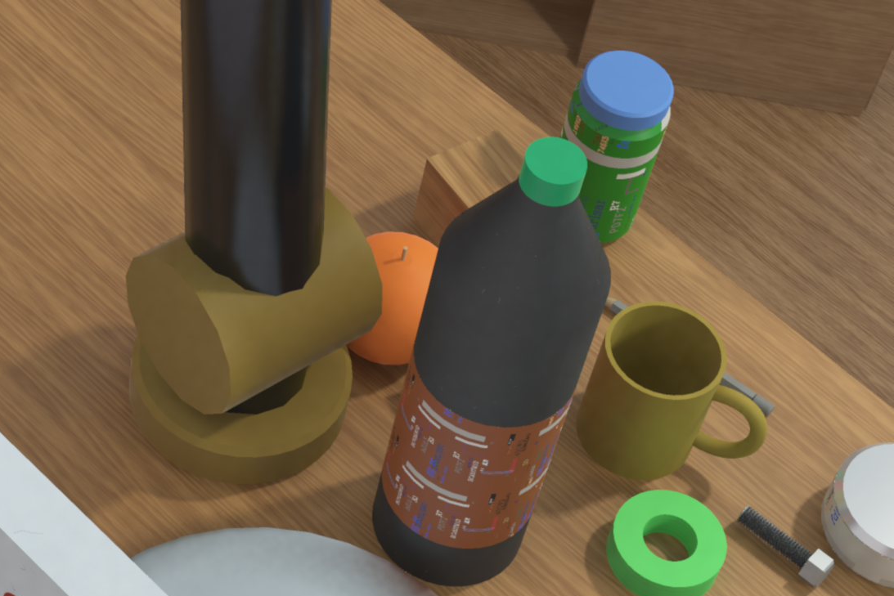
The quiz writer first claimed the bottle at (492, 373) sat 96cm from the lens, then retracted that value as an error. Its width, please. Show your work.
Depth ≈ 120.7 cm
Edges: (414, 339), (578, 381)
Size in pixels = √((578 - 414)² + (381 - 339)²) = 169 px
Focal length ≈ 2360 px
Real size = depth · size in pixels / focal length = 120.7 · 169 / 2360 = 8.6 cm
